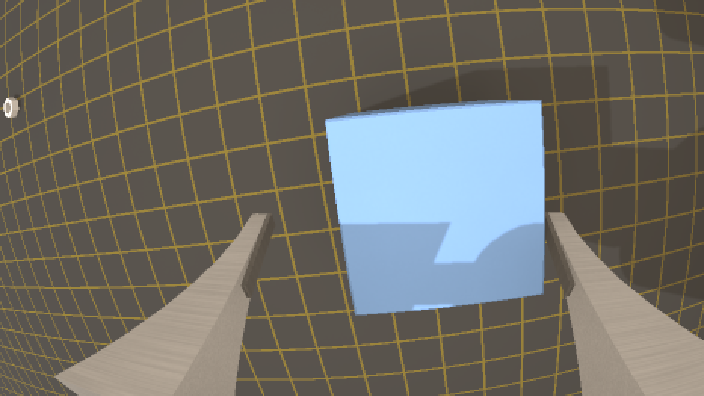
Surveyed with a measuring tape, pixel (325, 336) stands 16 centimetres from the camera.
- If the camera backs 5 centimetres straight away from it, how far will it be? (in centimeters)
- Going by the figure you gave, it's 21 centimetres.
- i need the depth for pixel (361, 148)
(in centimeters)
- That's 8.7 centimetres.
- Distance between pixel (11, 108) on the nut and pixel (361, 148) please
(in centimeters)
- It comes to 20.6 centimetres.
